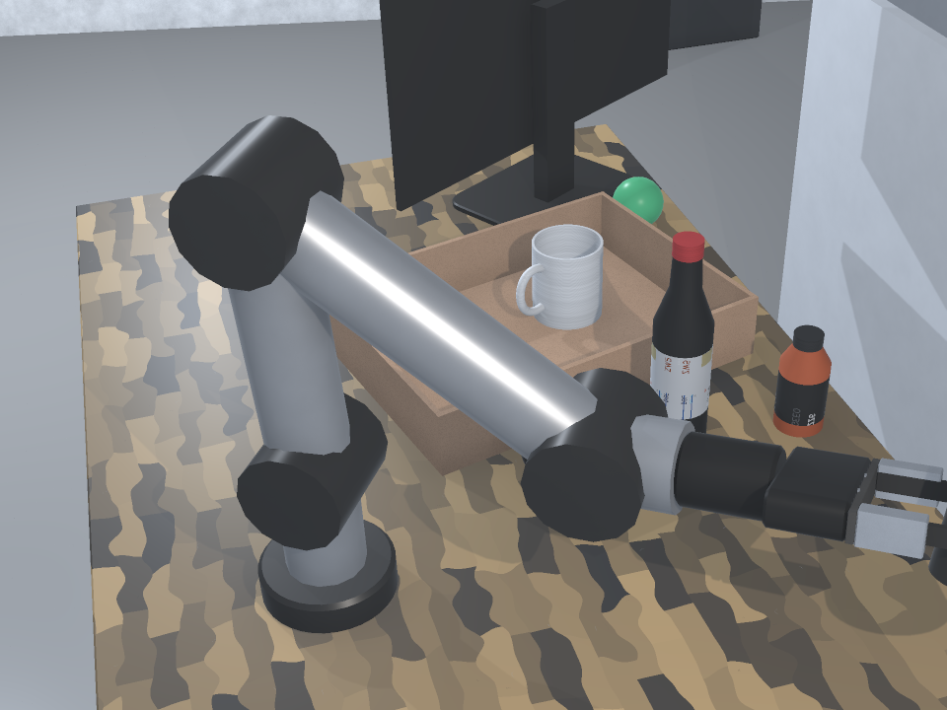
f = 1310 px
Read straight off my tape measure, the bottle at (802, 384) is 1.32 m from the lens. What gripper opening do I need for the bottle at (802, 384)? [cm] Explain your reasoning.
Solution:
Distance from the camera = 132.0 cm (as stated)
Edges: (777, 378), (828, 384)
Size in pixels = √((828 − 777)² + (384 − 378)²) = 51 px
Physical size = distance from the camera × size in pixels ÷ focal length = 132.0 × 51 ÷ 1310 = 5.1 cm
